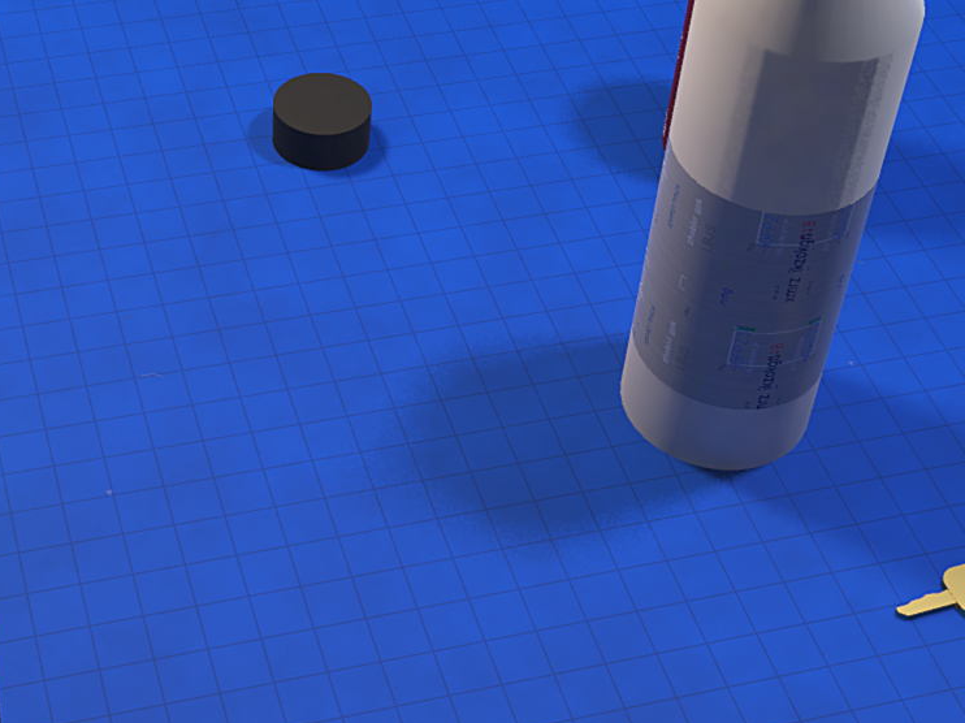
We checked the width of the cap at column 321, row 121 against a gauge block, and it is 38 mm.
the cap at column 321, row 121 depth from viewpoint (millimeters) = 826
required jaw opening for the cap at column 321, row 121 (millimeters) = 38
